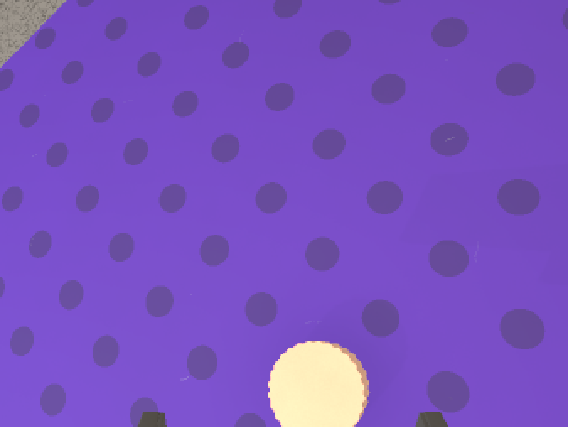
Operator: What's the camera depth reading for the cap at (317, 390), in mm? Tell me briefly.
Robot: The depth of the cap at (317, 390) is 186 mm.
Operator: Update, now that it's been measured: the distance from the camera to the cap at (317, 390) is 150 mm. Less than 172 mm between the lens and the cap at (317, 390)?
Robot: Yes.
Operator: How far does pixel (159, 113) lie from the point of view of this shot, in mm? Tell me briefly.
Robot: The camera sees pixel (159, 113) at a depth of 217 mm.
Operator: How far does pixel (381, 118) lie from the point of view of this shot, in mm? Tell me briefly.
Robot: The depth of pixel (381, 118) is 188 mm.
